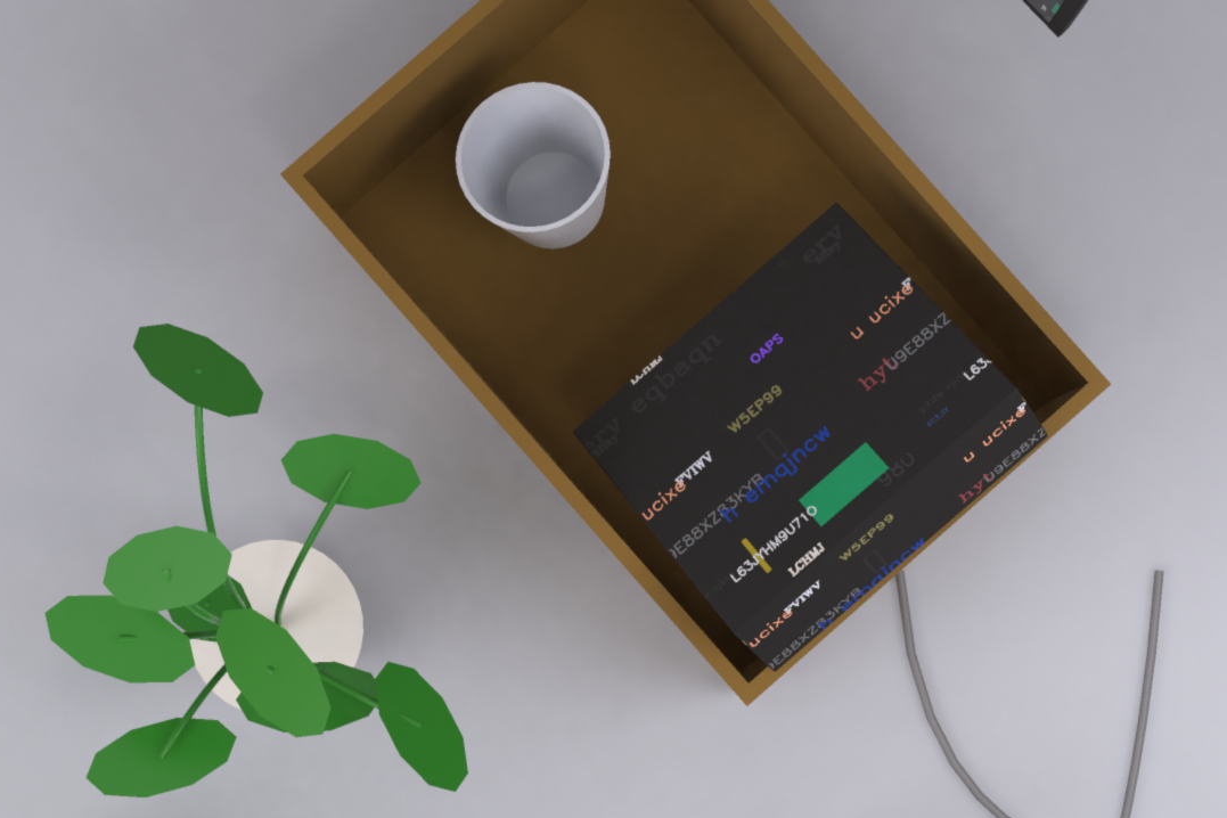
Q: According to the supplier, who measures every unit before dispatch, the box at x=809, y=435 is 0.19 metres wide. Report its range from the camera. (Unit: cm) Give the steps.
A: Real span = 19.0 cm (as stated)
Edge pixels: (670, 554), (946, 315)
Span in pixels = √((946 - 670)² + (554 - 315)²) = 365 px
Focal length ≈ 2730 px
Depth = focal length · real span / span in pixels = 2730 · 19.0 / 365 = 142.1 cm
